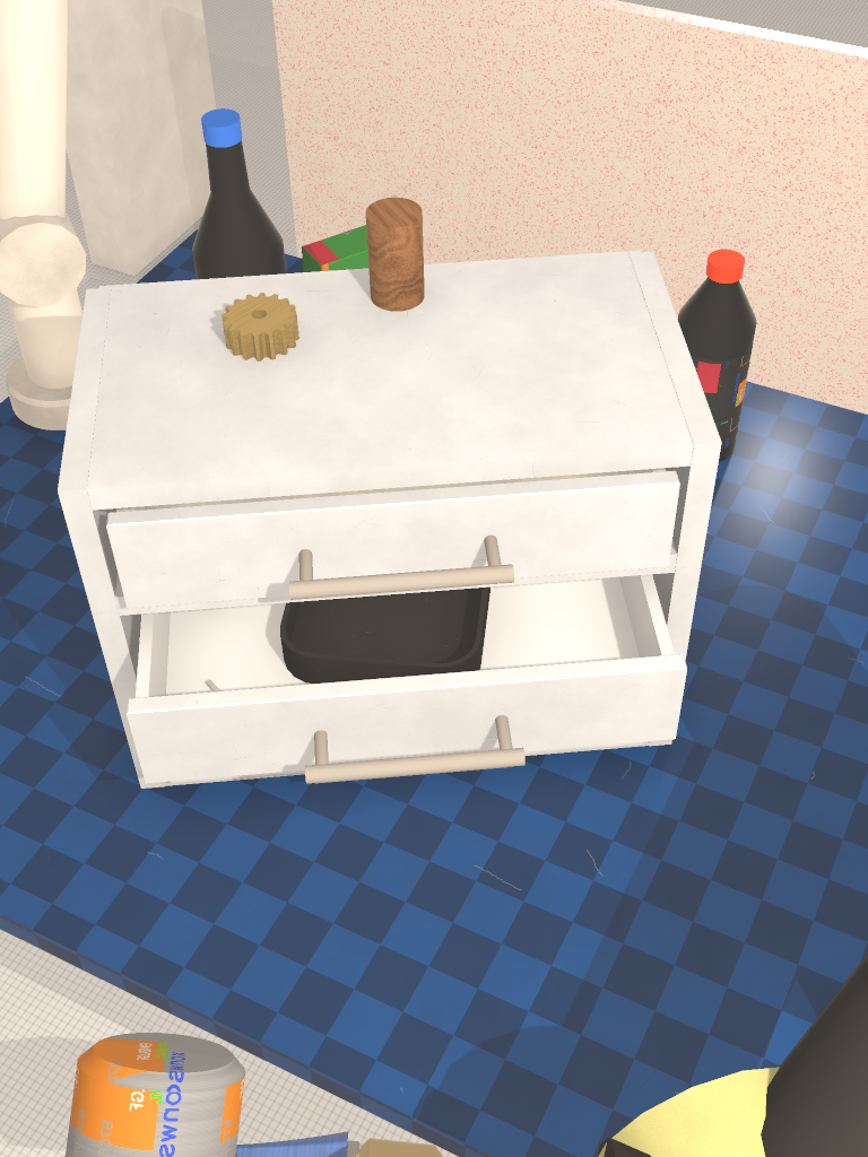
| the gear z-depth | 0.89 m |
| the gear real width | 0.05 m |
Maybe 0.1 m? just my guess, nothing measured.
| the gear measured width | 0.05 m |
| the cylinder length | 0.07 m |
